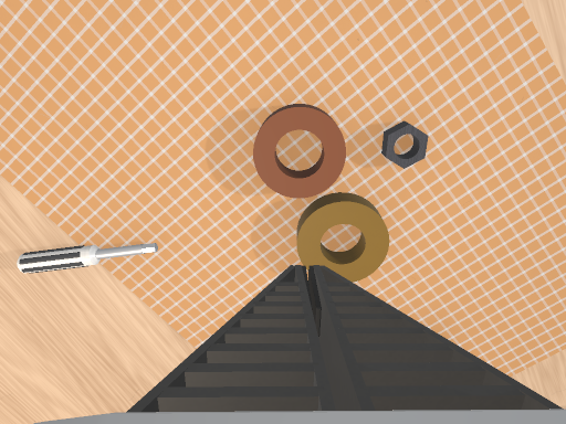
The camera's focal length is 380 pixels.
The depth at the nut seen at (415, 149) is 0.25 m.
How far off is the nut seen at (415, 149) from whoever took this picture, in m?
0.25 m
